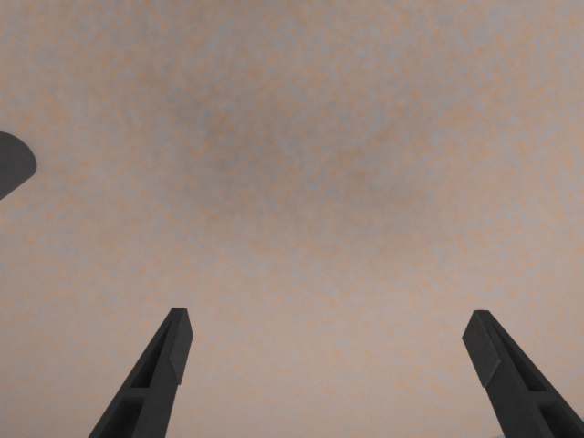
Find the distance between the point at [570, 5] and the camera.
16.8 cm
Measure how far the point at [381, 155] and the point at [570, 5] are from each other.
10.5 cm
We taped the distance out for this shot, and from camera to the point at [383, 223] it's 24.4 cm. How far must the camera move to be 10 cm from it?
14.4 cm
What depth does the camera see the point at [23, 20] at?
18.9 cm
